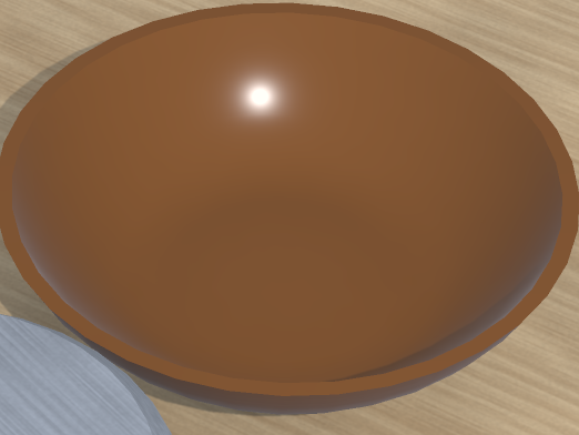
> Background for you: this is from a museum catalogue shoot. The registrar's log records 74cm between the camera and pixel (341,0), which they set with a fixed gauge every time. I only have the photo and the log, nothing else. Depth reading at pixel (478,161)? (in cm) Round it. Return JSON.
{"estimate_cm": 67}
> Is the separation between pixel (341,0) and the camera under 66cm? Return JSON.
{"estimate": false}
